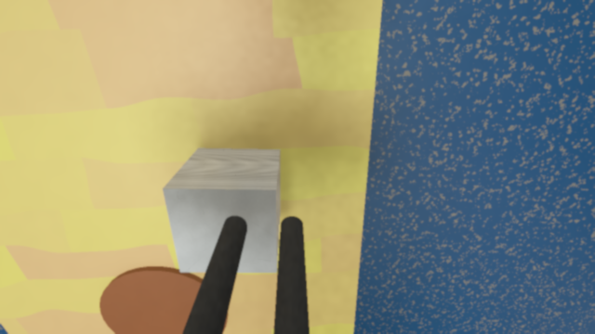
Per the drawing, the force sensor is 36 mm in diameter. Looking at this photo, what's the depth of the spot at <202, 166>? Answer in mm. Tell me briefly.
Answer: Roughly 125 mm.
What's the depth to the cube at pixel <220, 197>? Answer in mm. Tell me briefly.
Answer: 108 mm, roughly.
